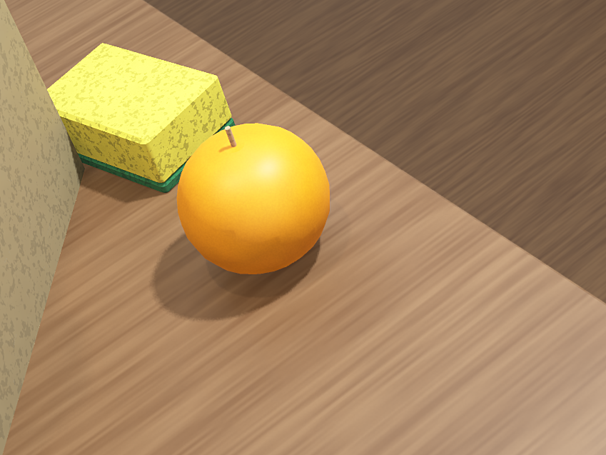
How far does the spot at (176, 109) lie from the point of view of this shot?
Approx. 65 centimetres.

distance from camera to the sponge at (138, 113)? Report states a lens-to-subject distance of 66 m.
That 66 m doesn't fit this picture. I'd estimate 65.5 centimetres.

